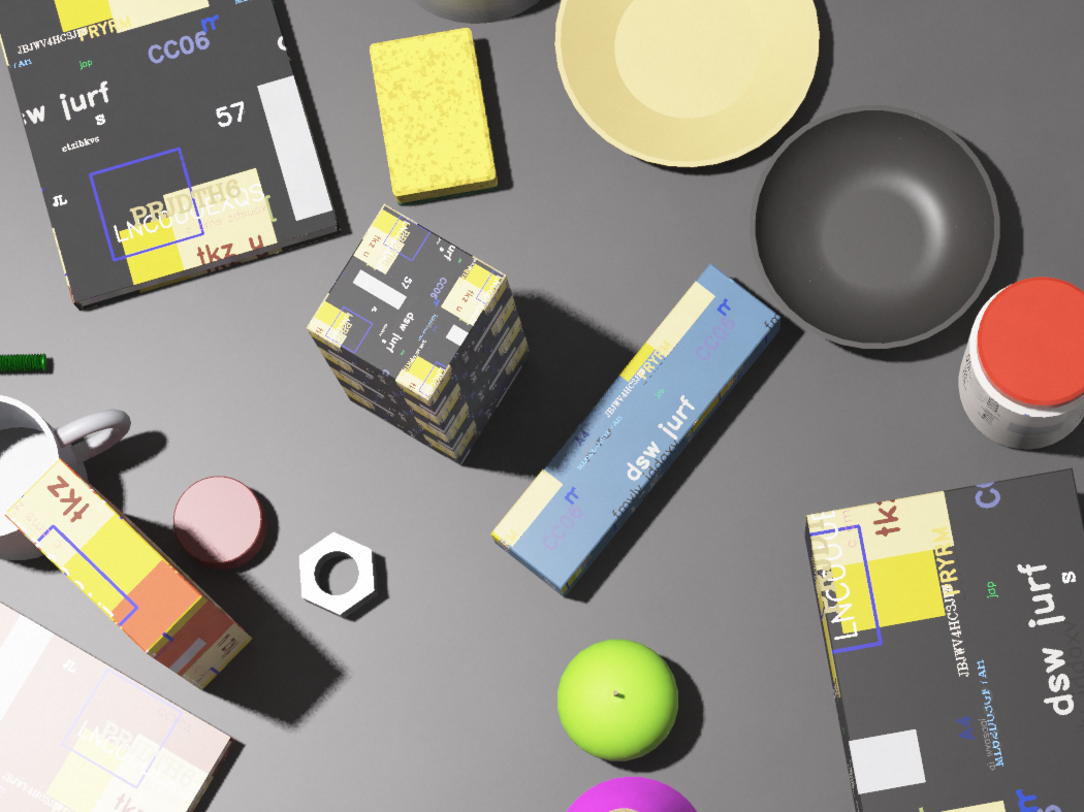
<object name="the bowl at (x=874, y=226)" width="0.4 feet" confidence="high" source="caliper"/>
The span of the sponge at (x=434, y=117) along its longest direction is 0.3 feet.
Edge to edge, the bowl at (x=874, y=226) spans 0.4 feet.
